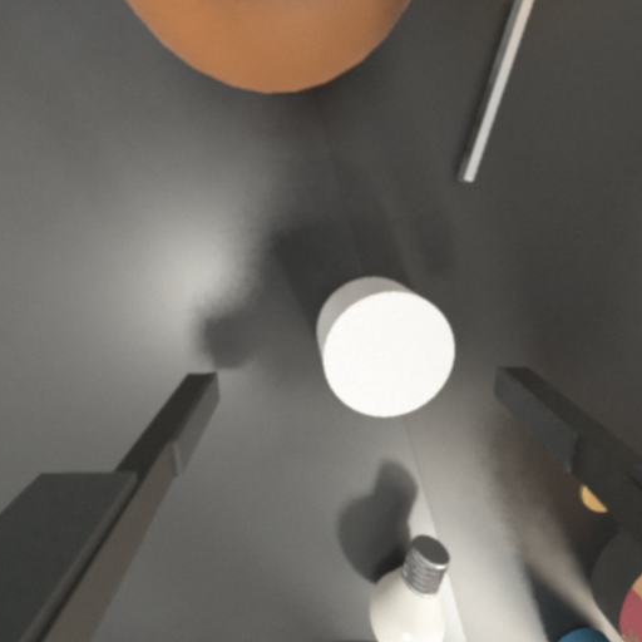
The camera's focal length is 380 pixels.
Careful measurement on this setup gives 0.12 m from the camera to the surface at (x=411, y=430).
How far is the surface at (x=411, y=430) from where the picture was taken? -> That's 0.12 m.
